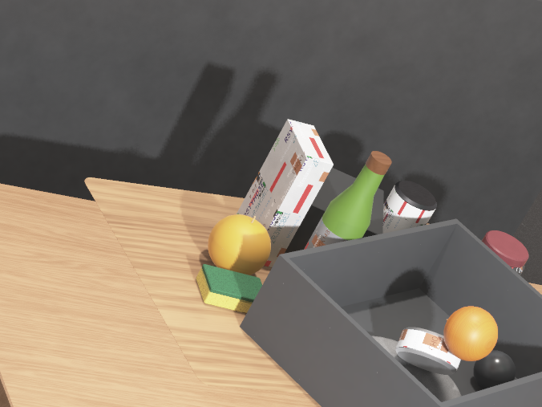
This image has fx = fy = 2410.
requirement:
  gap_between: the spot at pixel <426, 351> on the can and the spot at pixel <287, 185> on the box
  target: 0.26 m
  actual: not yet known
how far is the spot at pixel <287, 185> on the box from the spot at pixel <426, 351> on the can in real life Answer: 0.29 m
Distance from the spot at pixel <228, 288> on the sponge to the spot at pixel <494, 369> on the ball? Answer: 0.38 m
